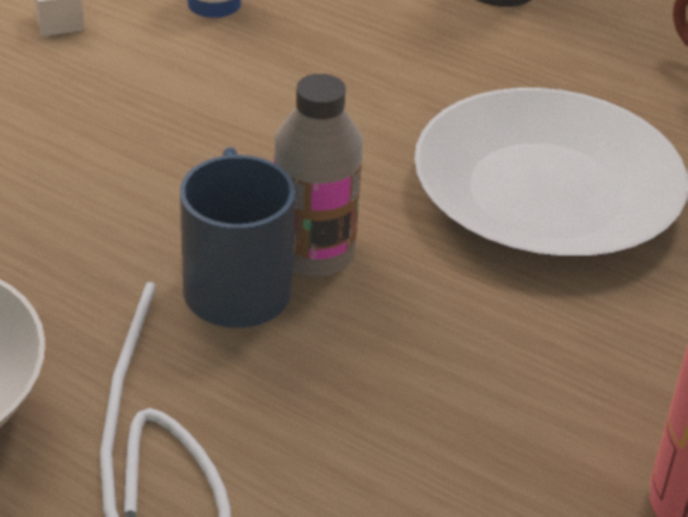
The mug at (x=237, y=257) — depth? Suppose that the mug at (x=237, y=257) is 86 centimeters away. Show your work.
Distance = 86.0 cm, as given
There's nothing to calculate: the depth is 86.0 cm.
